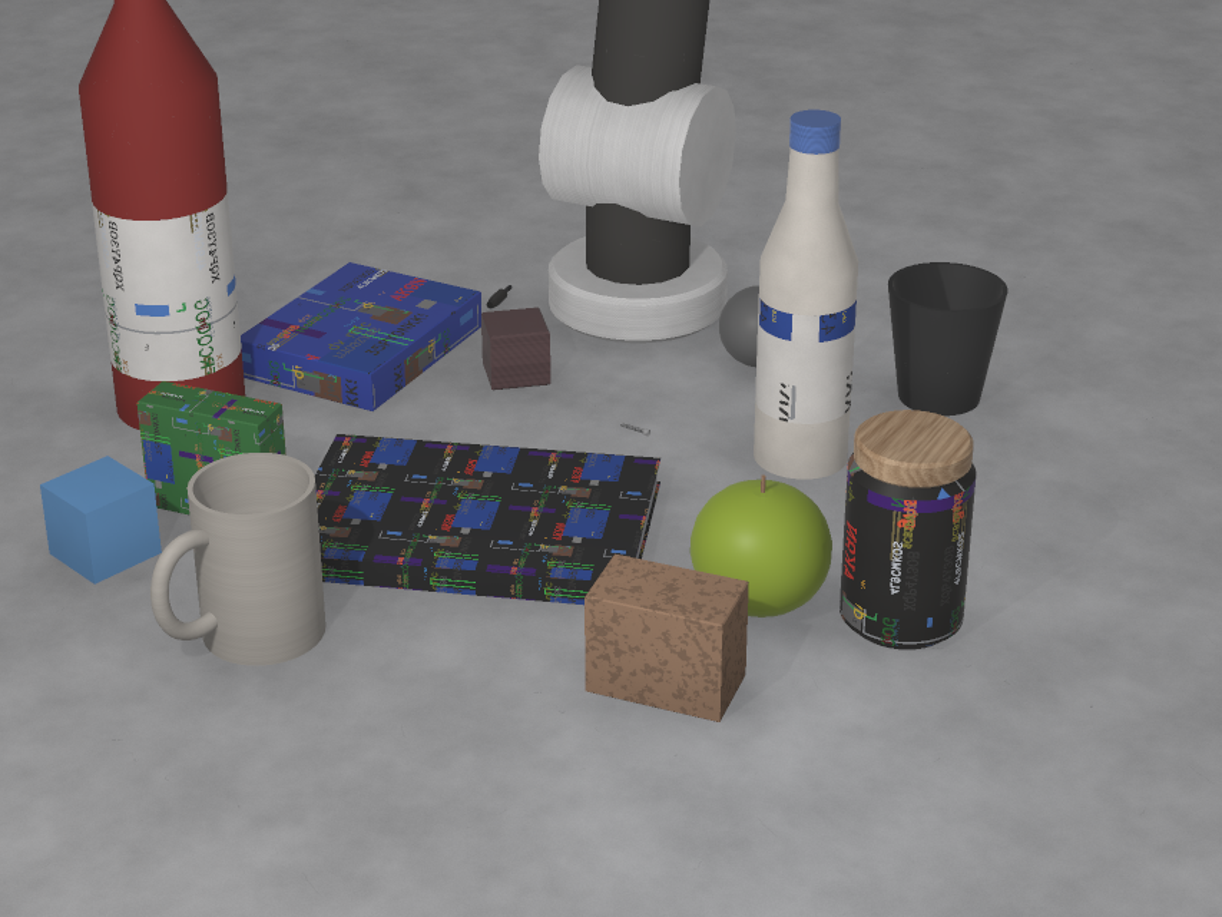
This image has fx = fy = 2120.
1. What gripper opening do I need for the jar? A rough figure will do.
About 7 cm
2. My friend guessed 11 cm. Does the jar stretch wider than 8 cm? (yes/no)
No
